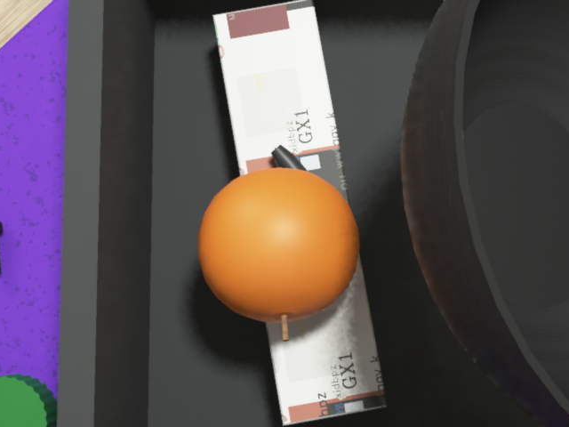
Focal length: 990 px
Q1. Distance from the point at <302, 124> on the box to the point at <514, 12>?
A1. about 12 cm

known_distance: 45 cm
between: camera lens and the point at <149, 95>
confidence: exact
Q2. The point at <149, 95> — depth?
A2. 45 cm

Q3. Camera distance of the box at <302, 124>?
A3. about 41.9 cm

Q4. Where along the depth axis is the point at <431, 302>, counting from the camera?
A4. about 44.6 cm

